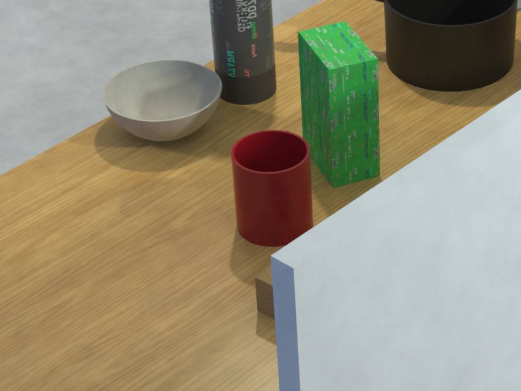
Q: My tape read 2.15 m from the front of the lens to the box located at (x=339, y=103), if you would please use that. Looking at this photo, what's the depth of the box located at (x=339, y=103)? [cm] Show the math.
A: Depth: about 215.0 cm, as given
Answer: 215.0 cm
